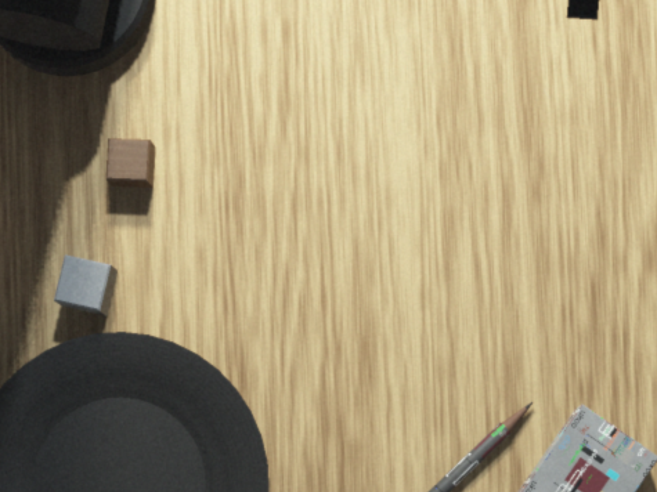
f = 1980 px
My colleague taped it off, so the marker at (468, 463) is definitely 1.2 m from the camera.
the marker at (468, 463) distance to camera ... 1.2 m
